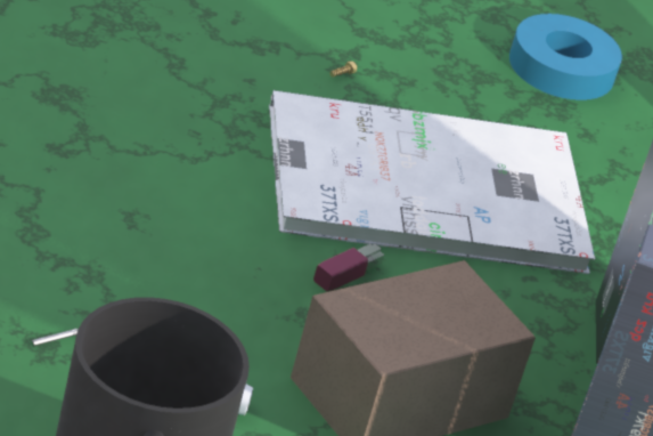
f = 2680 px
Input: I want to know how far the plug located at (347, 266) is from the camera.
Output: Approx. 5 ft.
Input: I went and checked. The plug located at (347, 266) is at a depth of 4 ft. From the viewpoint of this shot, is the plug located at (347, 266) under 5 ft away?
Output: Yes.
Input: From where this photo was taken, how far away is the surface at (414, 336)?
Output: Approx. 4 ft.
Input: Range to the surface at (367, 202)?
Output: Approx. 4 ft.
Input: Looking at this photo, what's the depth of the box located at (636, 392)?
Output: Approx. 3 ft.
